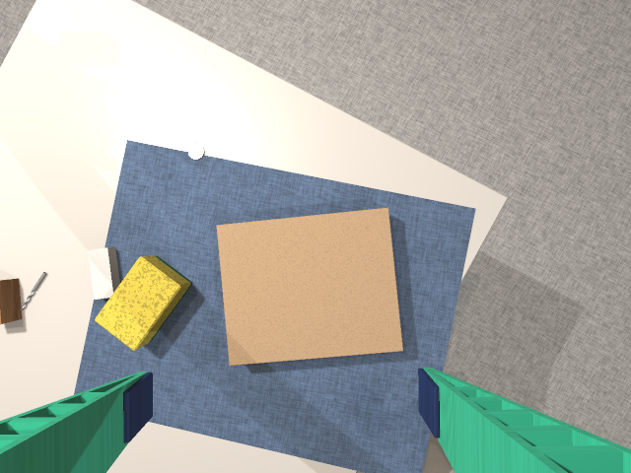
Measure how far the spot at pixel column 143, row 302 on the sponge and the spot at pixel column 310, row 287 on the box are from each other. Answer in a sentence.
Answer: As the crow flies, the spot at pixel column 143, row 302 on the sponge to the spot at pixel column 310, row 287 on the box is 0.218 metres.
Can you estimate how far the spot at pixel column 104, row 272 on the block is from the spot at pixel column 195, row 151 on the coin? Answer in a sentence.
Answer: As the crow flies, the spot at pixel column 195, row 151 on the coin to the spot at pixel column 104, row 272 on the block is 0.211 metres.
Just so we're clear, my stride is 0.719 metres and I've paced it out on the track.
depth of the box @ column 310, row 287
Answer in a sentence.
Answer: Seen from the camera, the box @ column 310, row 287 lies at a depth of 0.421 metres.
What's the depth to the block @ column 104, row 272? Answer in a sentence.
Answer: The block @ column 104, row 272 is at a depth of 0.454 metres.
